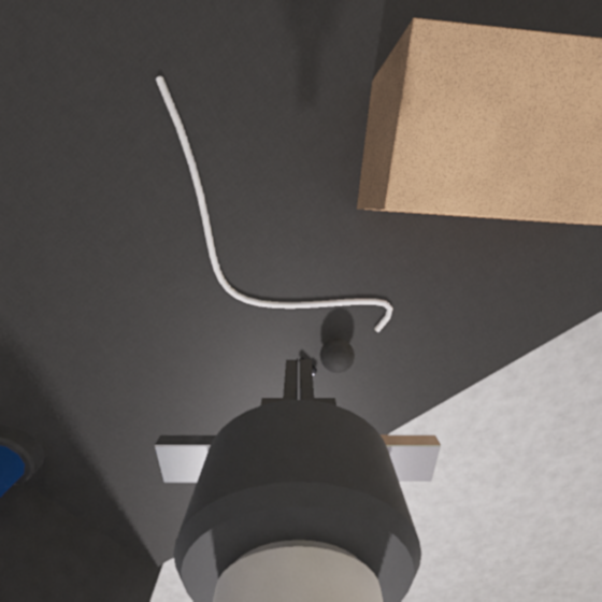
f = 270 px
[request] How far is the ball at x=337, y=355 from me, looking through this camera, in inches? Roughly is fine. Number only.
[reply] 13
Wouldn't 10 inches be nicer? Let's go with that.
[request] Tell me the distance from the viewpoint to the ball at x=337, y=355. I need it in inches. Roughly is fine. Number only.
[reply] 13
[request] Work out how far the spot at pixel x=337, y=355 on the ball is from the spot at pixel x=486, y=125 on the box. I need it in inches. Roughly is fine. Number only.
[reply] 10
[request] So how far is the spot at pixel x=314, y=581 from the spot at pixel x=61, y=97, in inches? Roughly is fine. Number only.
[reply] 16
